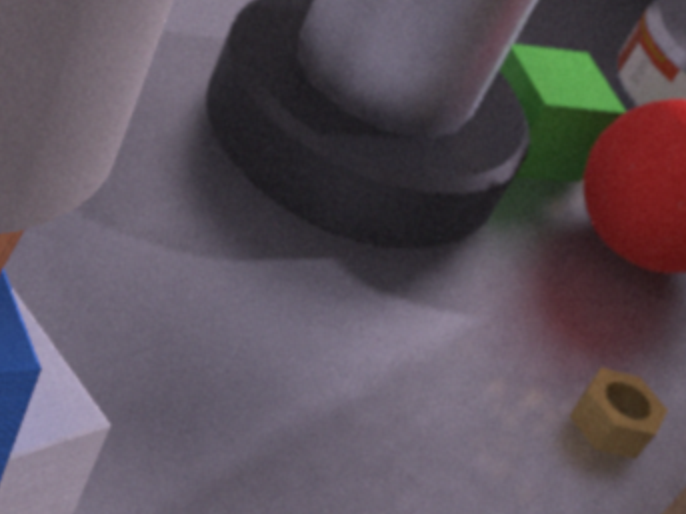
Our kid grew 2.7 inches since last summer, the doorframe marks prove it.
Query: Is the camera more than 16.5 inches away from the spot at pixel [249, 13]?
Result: yep
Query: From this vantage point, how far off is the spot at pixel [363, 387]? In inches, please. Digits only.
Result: 19.4
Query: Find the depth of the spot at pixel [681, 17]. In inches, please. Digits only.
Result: 27.2
